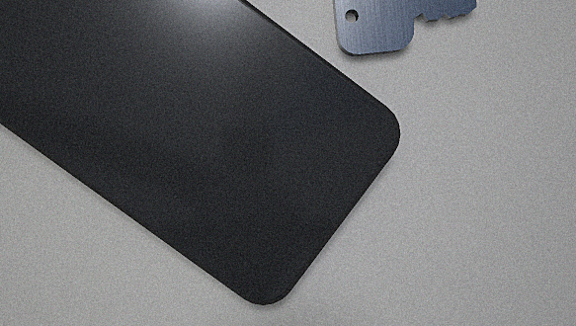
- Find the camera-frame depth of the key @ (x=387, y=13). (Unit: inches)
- 4.8 inches or so.
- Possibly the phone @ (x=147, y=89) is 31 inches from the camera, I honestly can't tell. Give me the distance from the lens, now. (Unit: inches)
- Roughly 4.4 inches.
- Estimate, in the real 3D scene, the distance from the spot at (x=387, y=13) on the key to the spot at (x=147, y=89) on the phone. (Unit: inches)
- ~2.9 inches
